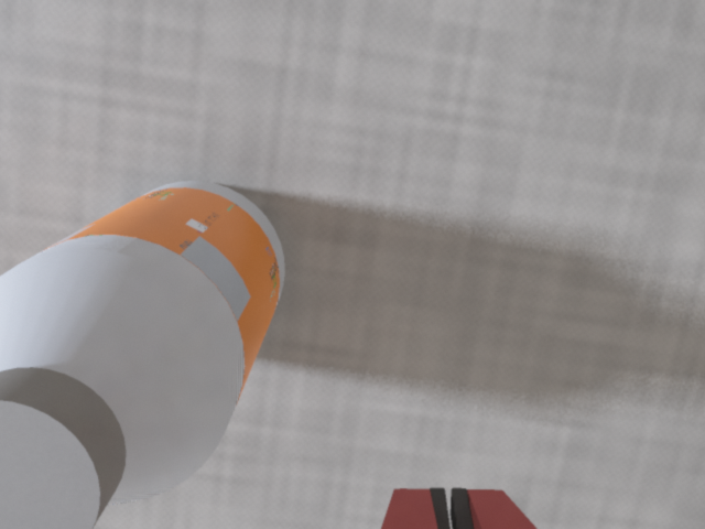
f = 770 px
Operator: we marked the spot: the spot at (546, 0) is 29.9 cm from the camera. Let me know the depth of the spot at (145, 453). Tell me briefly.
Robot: It's 18.6 cm away.
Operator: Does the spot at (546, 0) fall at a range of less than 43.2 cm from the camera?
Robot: Yes.
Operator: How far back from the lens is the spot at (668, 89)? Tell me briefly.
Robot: That's 30.6 cm.
